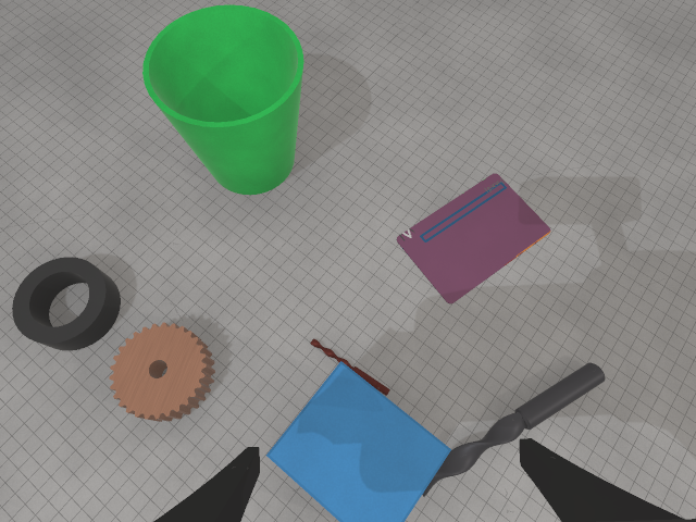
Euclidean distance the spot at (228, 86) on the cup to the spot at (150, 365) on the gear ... 17.4 centimetres
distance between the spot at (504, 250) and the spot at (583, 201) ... 6.8 centimetres
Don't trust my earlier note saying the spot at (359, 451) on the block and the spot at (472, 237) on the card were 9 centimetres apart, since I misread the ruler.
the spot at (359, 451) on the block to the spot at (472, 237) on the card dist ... 15.8 centimetres
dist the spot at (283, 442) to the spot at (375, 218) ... 15.5 centimetres
